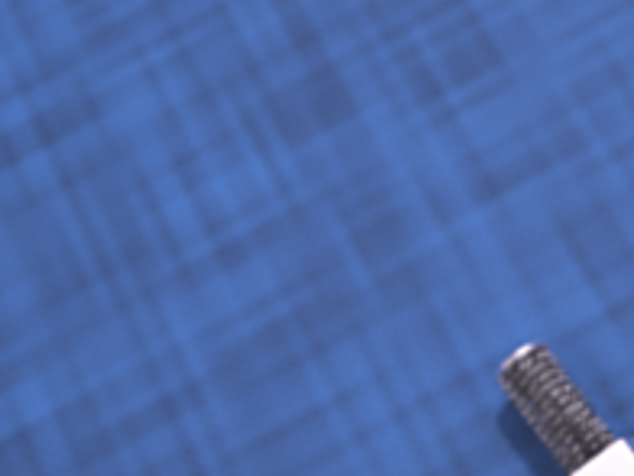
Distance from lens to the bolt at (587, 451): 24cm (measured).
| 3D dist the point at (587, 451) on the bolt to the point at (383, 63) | 8cm |
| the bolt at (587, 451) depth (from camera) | 24cm |
